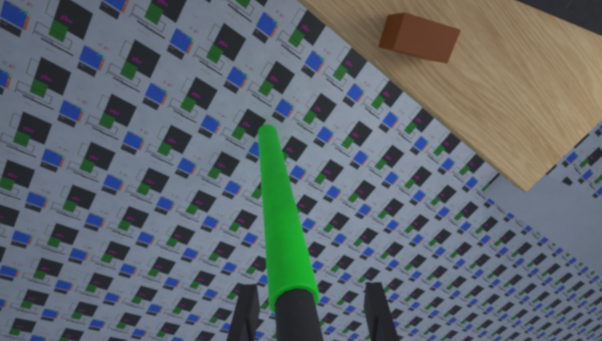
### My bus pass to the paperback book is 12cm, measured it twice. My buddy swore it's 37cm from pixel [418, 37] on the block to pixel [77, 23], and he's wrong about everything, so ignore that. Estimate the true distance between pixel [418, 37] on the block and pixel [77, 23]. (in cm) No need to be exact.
124cm.

